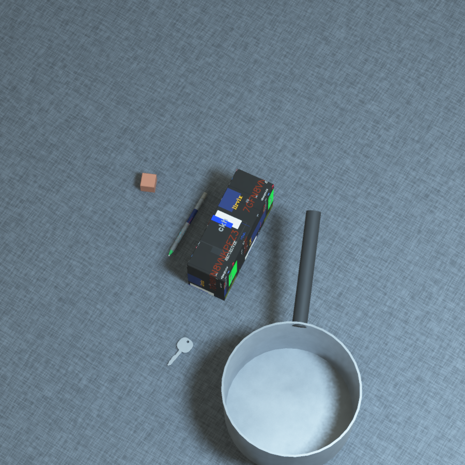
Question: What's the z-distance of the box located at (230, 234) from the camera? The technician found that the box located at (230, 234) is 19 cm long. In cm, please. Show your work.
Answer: True size = 19.0 cm (from the question)
Edge pixels: (202, 289), (259, 178)
Apparent size = sqrt((259 - 202)^2 + (289 - 178)^2) = 125 px
Focal length: about 1600 px
Depth = focal length * true size / apparent size = 1600 * 19.0 / 125 = 243.2 cm
